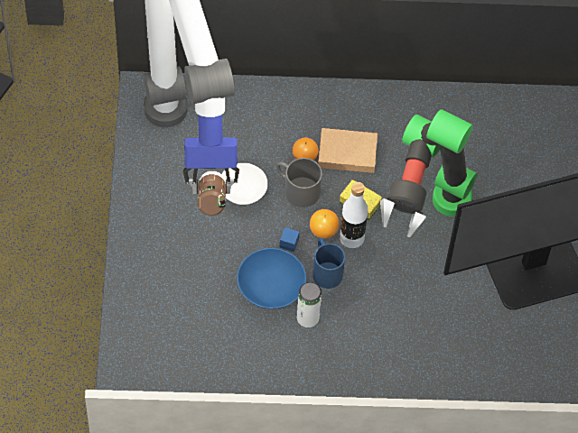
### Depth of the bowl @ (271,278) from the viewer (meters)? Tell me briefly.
The bowl @ (271,278) is at a depth of 4.54 metres.

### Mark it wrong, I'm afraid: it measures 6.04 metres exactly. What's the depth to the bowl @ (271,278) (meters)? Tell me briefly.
Measured from the camera, the bowl @ (271,278) is 6.04 metres away.

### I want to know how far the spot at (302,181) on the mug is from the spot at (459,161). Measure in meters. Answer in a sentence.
The spot at (302,181) on the mug and the spot at (459,161) are 0.63 metres apart.

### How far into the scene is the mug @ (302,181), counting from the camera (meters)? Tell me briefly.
The scene depth at the mug @ (302,181) is 6.23 metres.

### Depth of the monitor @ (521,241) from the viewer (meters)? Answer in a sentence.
The z-distance from the camera to the monitor @ (521,241) is 5.86 metres.

